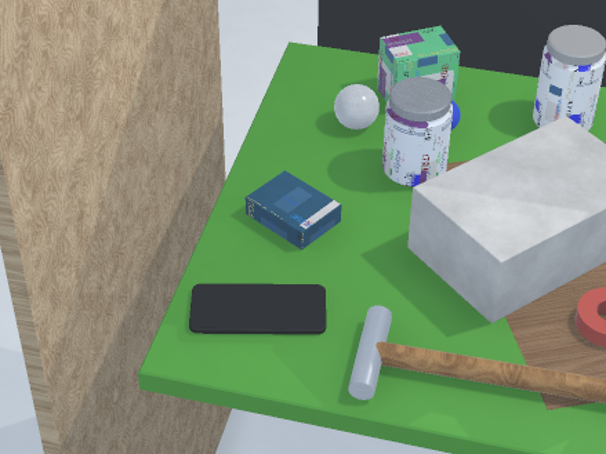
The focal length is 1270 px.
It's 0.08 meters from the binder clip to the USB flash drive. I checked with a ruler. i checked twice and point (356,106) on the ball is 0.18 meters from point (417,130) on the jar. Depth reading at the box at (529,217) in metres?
1.86 meters

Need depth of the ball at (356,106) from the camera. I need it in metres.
2.16 meters

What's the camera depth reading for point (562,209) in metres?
1.87 meters

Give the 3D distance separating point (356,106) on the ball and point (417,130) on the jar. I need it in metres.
0.18 meters

